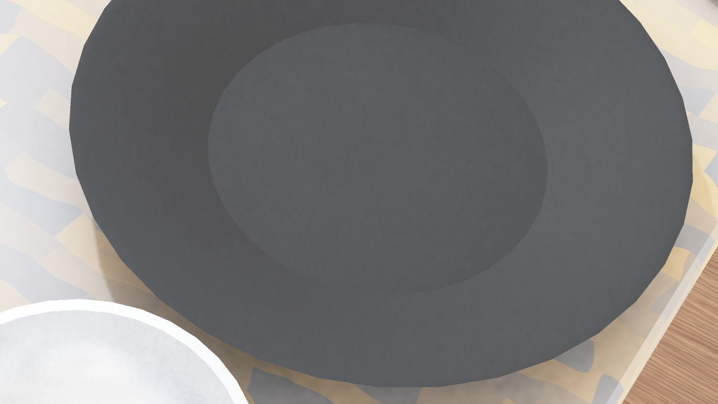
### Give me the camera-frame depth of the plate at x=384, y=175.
The plate at x=384, y=175 has a depth from the camera of 42.6 cm.

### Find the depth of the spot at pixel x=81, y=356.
Seen from the camera, the spot at pixel x=81, y=356 lies at a depth of 37.5 cm.

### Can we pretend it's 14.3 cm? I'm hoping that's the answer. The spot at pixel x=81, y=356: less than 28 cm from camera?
no

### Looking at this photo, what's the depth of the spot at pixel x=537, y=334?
The z-distance from the camera to the spot at pixel x=537, y=334 is 38.4 cm.

